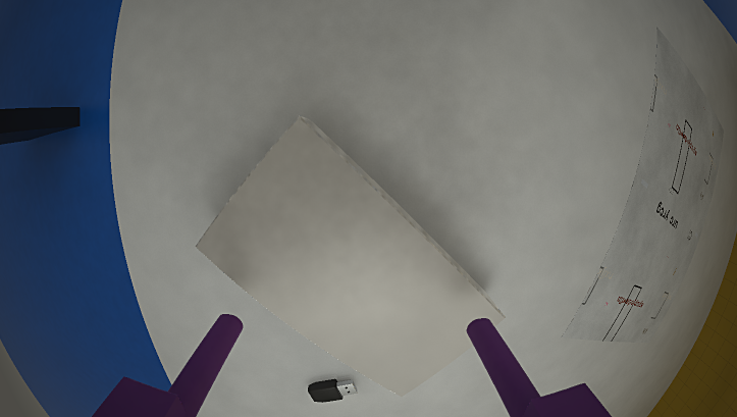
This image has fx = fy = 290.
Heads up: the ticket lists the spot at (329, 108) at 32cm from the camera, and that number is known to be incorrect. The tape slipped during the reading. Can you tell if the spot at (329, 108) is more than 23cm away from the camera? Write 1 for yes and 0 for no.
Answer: 0
